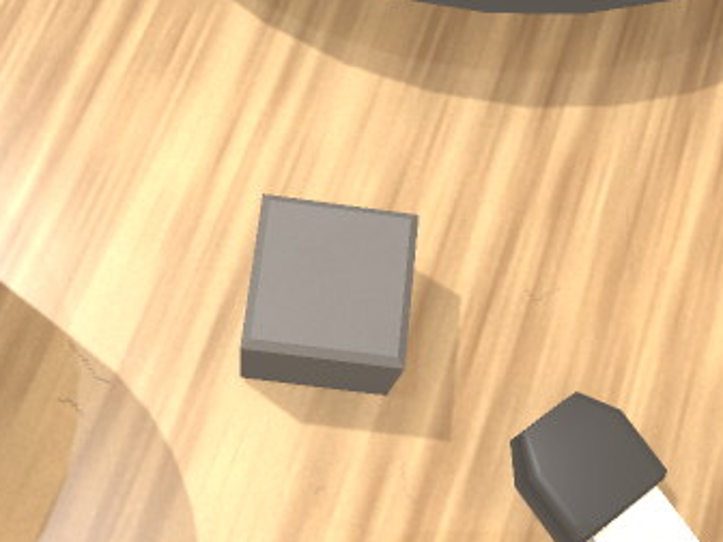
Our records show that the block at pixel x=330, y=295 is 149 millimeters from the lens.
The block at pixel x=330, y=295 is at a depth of 149 millimeters.
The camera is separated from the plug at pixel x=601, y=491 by 157 millimeters.
